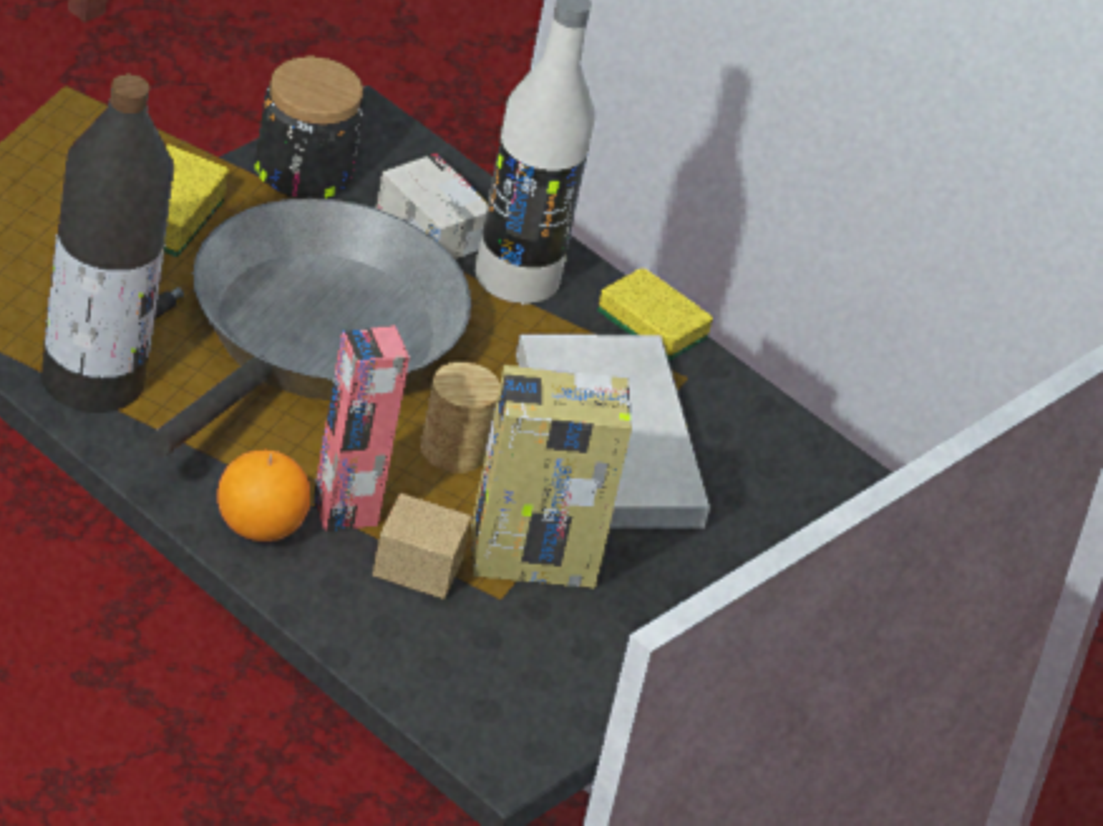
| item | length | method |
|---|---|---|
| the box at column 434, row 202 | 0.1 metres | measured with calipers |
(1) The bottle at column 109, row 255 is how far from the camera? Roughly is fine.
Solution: 3.6 metres
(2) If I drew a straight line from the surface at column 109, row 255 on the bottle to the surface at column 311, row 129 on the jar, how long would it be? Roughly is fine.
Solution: 0.4 metres
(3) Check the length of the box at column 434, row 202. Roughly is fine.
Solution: 0.1 metres
